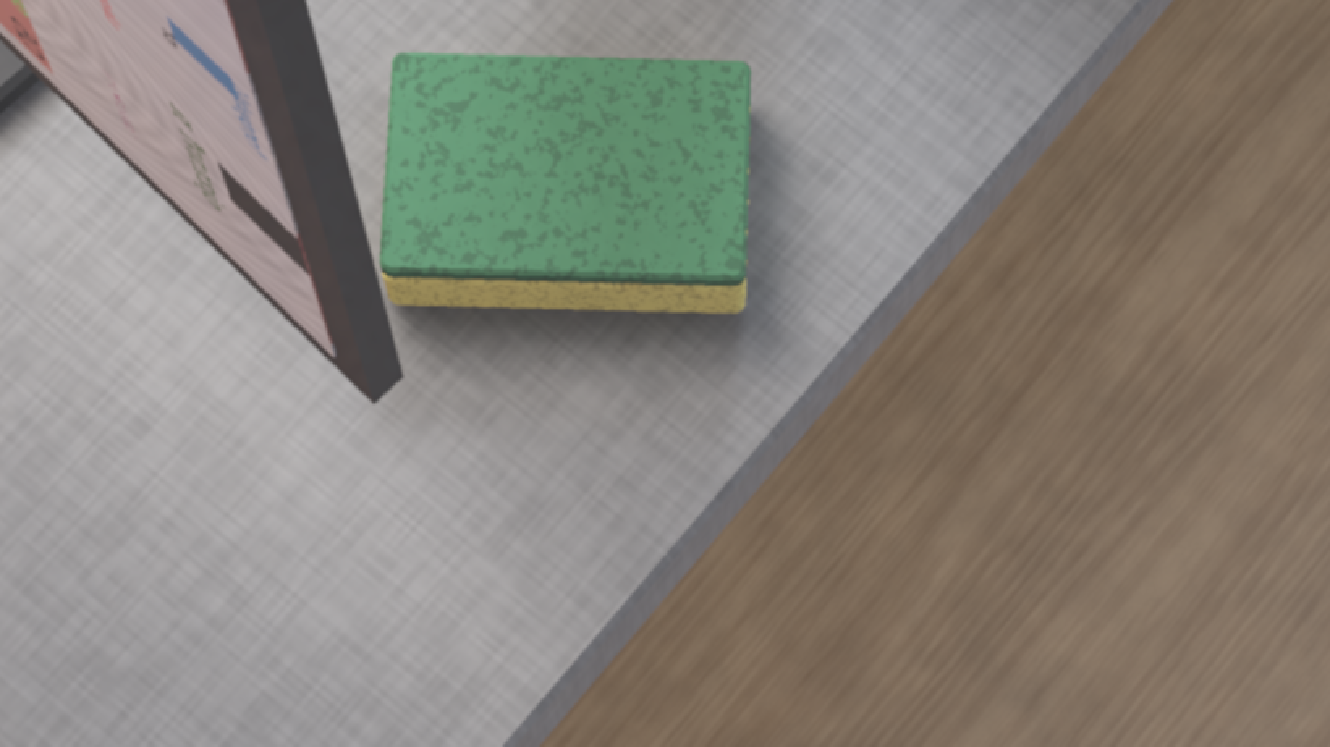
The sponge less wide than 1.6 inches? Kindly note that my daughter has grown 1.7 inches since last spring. no
